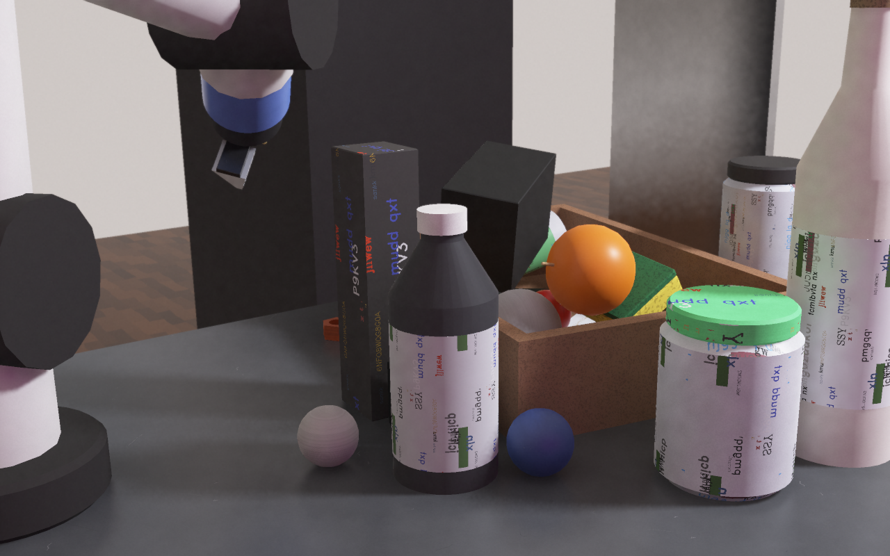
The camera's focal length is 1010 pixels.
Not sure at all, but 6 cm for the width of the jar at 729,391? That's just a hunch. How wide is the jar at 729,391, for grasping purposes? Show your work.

Depth: about 60.4 cm
Edge pixels: (657, 387), (799, 398)
Apparent span = sqrt((799 - 657)^2 + (398 - 387)^2) = 142 px
Real span = depth * apparent span / focal length = 60.4 * 142 / 1010 = 8.5 cm
